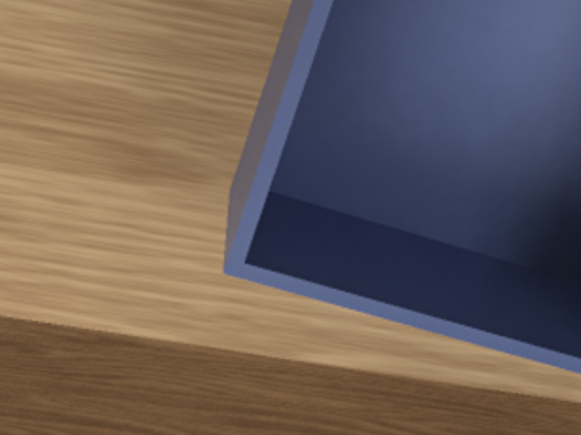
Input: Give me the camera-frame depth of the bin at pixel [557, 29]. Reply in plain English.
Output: The depth of the bin at pixel [557, 29] is 18.3 in.
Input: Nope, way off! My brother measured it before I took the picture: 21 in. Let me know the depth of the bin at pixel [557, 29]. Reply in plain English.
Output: The z-distance from the camera to the bin at pixel [557, 29] is 21 in.
